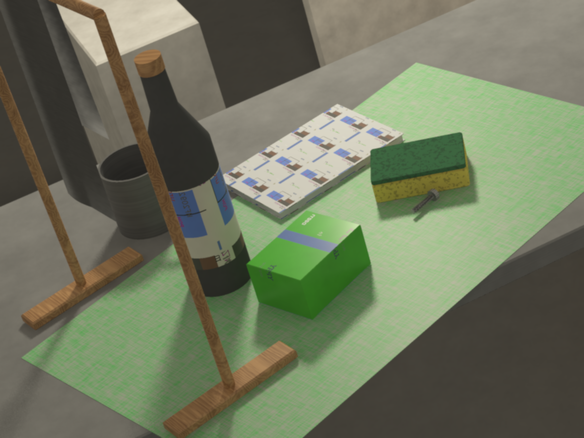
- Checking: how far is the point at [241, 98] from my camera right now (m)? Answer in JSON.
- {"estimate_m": 4.17}
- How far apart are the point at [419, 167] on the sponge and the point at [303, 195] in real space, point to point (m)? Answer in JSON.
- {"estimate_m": 0.15}
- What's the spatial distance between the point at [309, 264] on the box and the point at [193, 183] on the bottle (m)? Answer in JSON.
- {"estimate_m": 0.16}
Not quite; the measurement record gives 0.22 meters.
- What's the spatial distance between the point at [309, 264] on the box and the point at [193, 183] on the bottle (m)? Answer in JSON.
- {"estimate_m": 0.22}
